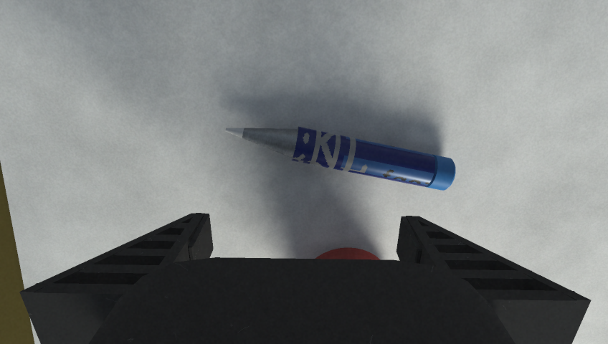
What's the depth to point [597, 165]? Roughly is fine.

6in.

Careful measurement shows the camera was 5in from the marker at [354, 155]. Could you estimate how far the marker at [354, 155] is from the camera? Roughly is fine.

5in.

